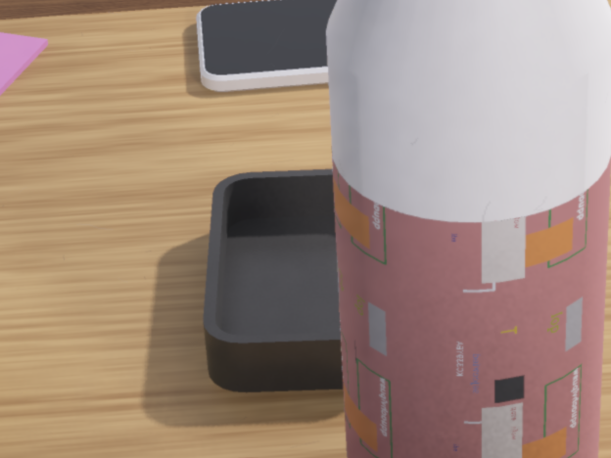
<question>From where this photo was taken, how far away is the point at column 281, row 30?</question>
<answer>around 90.6 centimeters</answer>
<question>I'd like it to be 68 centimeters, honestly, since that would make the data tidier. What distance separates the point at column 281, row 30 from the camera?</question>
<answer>around 90.6 centimeters</answer>
